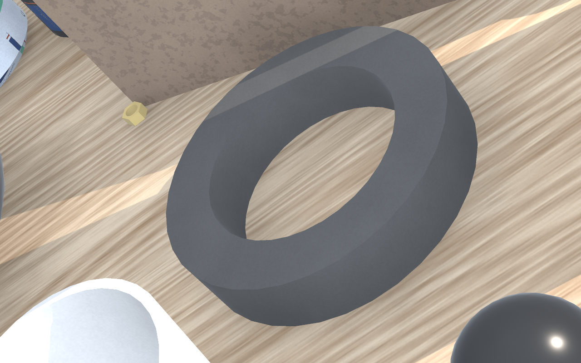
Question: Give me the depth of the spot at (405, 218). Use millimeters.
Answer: 350 millimetres

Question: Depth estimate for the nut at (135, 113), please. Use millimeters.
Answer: 498 millimetres

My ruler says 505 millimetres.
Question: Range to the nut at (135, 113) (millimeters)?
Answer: 505 millimetres

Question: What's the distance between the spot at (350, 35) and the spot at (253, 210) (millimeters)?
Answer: 76 millimetres

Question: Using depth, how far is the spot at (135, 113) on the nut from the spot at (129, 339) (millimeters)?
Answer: 215 millimetres

